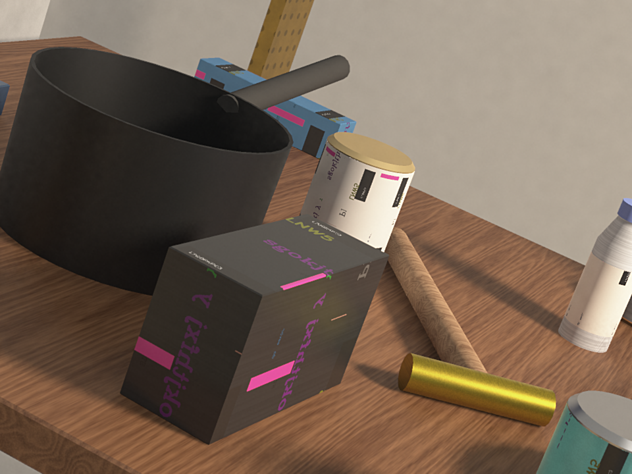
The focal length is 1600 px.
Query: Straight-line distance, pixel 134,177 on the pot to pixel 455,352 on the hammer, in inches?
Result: 10.5 in
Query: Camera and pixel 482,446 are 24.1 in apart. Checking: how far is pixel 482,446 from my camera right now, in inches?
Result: 24.1 in
